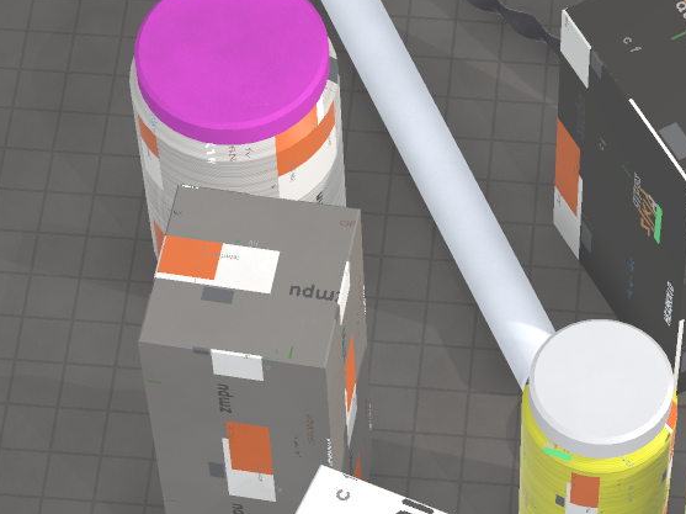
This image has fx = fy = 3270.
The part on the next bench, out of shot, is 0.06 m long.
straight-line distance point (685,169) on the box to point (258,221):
0.18 m
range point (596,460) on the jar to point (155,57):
0.25 m
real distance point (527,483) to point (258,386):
0.14 m
